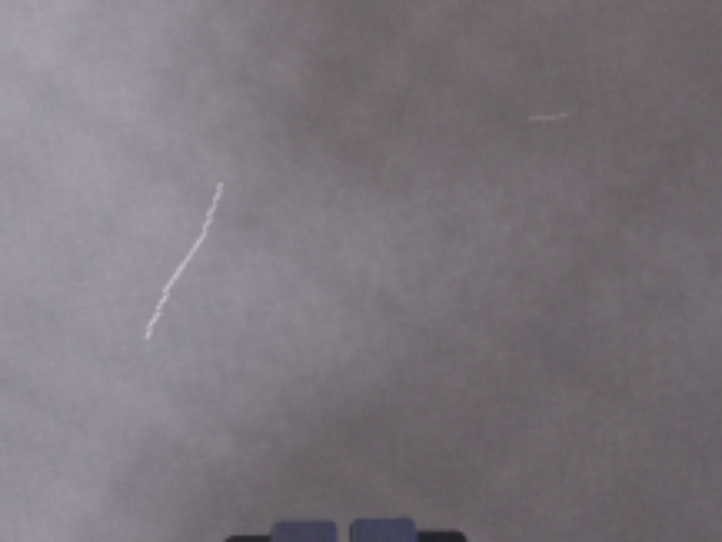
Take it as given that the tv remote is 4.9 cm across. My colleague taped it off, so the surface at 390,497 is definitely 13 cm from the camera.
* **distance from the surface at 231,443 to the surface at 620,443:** 4 cm
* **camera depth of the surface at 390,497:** 13 cm
